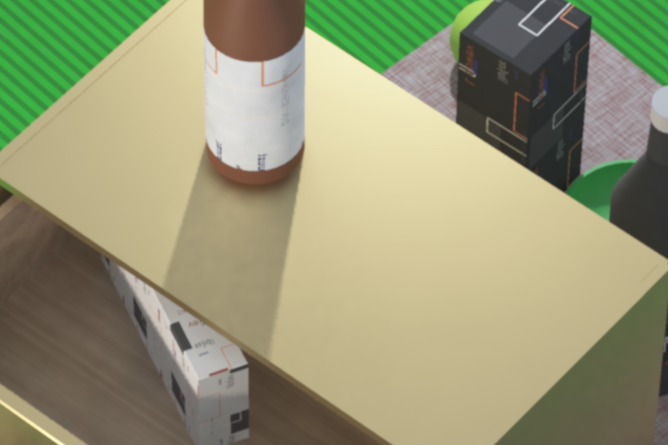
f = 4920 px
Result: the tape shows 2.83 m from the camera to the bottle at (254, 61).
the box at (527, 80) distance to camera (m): 3.05
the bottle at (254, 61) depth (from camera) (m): 2.83
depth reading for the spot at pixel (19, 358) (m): 2.97
